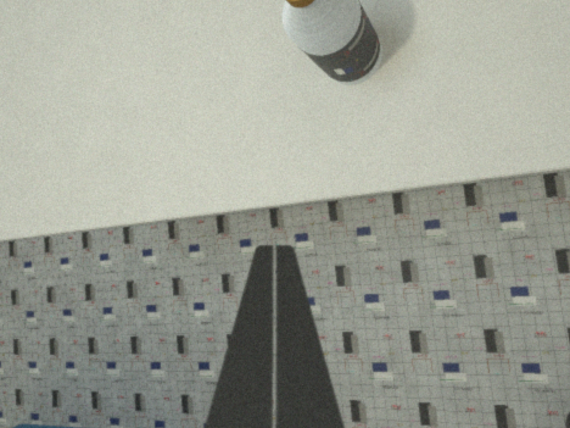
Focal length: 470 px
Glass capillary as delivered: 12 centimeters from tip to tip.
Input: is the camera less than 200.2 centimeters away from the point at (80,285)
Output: Yes
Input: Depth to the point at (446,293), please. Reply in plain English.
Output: Approximately 120.2 centimeters.
